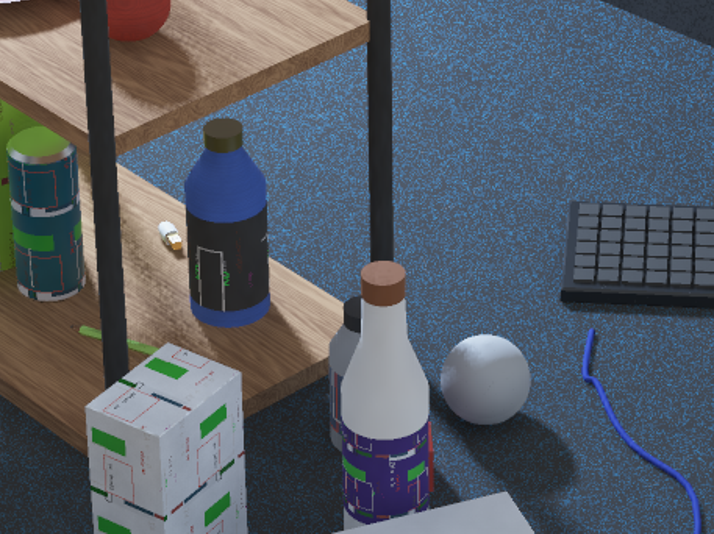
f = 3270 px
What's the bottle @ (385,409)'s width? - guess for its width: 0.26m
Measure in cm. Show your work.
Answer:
Depth ≈ 222.0 cm
Endpoints: (340, 396), (426, 394)
Size in the image = √((426 − 340)² + (396 − 394)²) = 86 px
True size = depth × size in the image / focal length = 222.0 × 86 / 3270 = 5.8 cm
